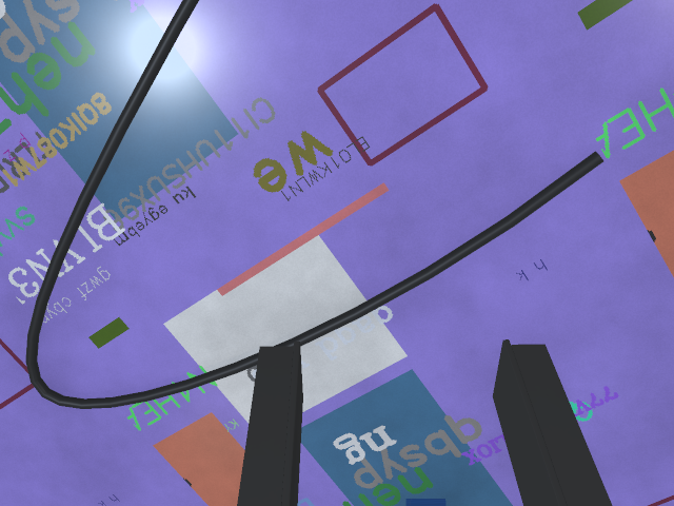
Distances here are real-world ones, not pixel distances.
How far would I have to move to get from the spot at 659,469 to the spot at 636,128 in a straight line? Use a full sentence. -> In the real scene, the spot at 659,469 and the spot at 636,128 are separated by 20.4 cm, point to point.
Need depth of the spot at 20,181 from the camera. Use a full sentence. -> The range from the camera to the spot at 20,181 is 33.4 cm.
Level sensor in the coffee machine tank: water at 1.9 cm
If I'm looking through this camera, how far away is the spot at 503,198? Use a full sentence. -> The camera is separated from the spot at 503,198 by 31.5 cm.
